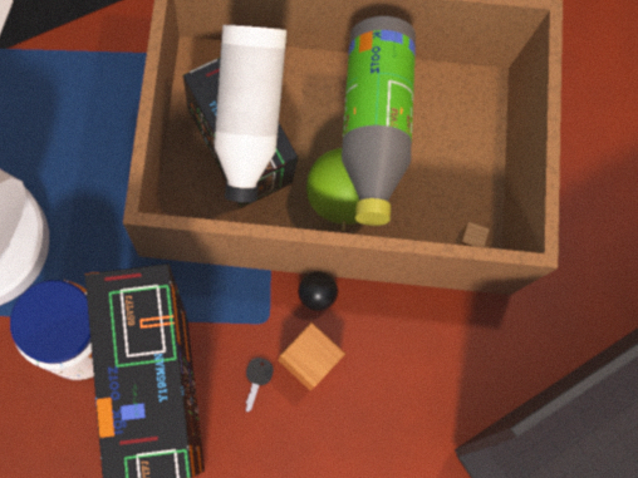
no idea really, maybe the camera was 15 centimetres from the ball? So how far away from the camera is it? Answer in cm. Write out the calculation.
Real size: about 3.8 cm
Edges: (298, 291), (337, 291)
Apparent size = 337 - 298 = 39 px
Focal length: about 800 px
Depth = focal length * real size / apparent size = 800 * 3.8 / 39 = 77.9 cm
